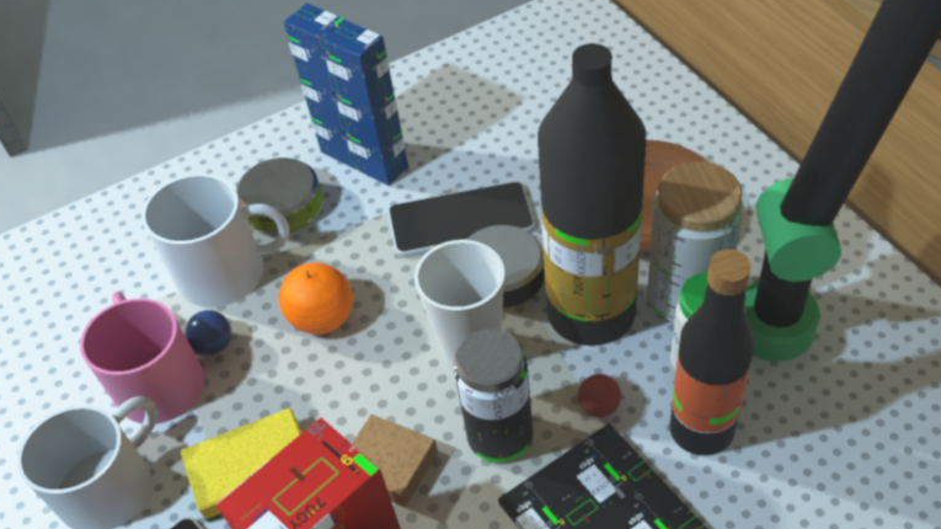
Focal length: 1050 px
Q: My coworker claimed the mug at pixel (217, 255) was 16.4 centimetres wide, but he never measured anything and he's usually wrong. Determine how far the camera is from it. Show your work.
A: True size ≈ 12.6 cm
Endpoints: (147, 199), (261, 274)
Size in pixels = √((261 - 147)² + (274 - 199)²) = 136 px
Distance = focal length · true size / size in pixels = 1050 · 12.6 / 136 = 97.3 cm
